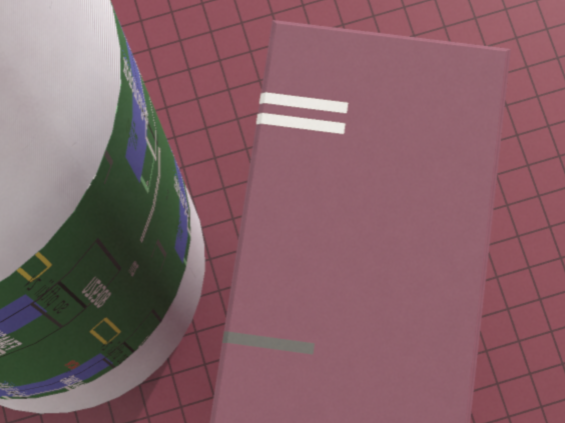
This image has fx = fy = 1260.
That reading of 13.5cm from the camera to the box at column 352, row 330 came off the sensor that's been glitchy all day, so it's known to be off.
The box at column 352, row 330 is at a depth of 18.3cm.
